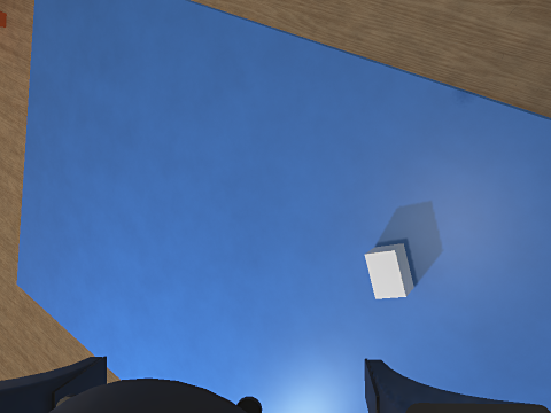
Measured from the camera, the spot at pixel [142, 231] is 65.6 cm away.
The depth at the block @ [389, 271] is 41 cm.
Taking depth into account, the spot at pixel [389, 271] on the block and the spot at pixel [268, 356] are 23.6 cm apart.
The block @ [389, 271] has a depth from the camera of 41 cm.
